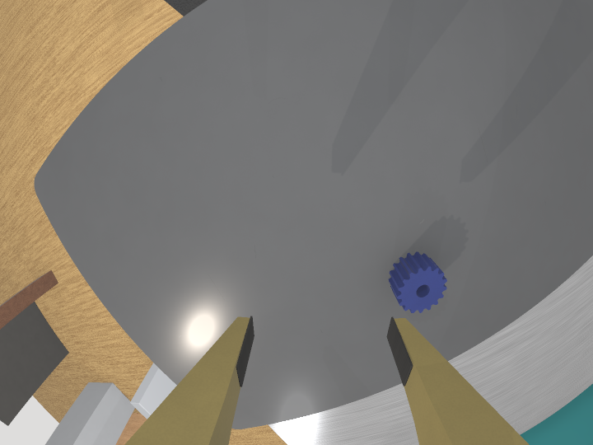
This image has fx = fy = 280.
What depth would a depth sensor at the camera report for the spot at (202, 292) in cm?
19.7
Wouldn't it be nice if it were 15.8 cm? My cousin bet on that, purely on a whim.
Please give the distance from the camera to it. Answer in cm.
19.7
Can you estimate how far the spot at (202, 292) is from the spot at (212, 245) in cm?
4.1
